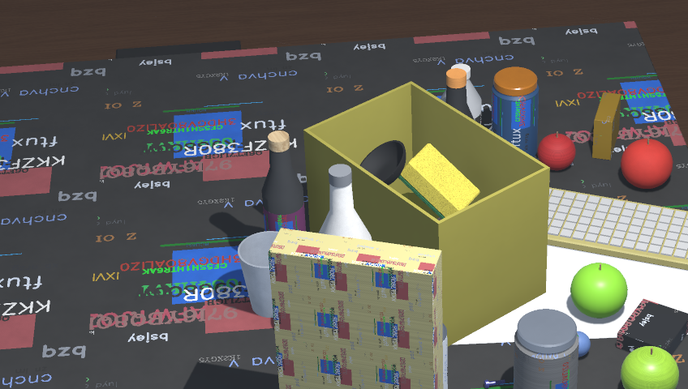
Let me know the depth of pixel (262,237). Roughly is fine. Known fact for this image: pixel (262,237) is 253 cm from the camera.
253 cm.
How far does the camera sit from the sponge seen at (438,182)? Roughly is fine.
250 cm.
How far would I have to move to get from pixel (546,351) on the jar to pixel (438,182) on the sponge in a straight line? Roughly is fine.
34 cm.
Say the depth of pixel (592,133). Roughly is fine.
288 cm.
